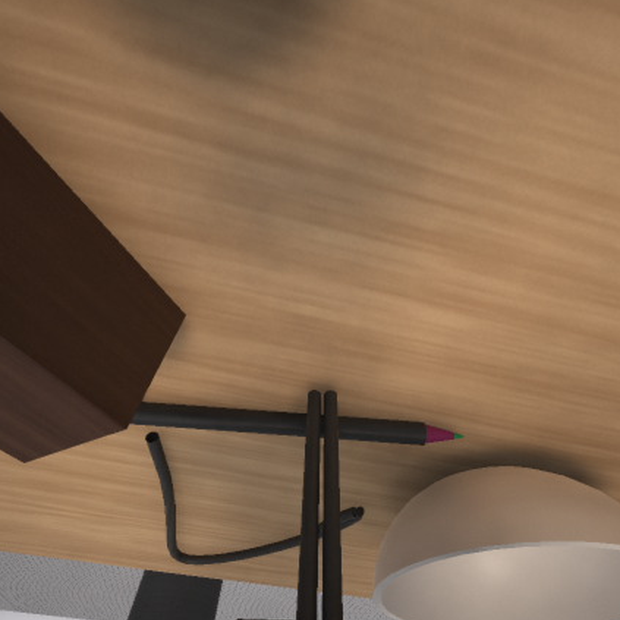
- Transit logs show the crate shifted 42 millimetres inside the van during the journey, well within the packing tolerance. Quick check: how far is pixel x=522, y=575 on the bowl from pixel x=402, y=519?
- 82 millimetres.
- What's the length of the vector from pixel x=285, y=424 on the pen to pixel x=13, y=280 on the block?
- 82 millimetres.
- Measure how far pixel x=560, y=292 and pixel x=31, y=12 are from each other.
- 121 millimetres.
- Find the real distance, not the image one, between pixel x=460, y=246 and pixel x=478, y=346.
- 33 millimetres.
